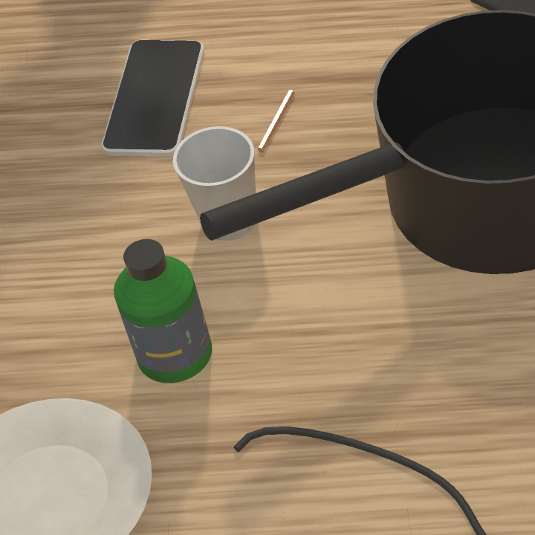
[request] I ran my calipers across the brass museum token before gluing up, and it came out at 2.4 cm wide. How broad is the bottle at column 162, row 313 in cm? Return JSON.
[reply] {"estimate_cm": 5.9}
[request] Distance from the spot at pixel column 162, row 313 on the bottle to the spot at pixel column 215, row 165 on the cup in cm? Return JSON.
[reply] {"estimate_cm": 19.8}
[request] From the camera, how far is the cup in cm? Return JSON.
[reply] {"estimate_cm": 132.5}
